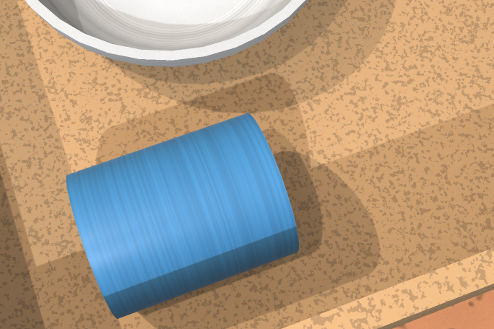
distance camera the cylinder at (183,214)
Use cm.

17.9 centimeters

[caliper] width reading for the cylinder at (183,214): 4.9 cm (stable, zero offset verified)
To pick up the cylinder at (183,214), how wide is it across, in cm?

4.9 centimeters

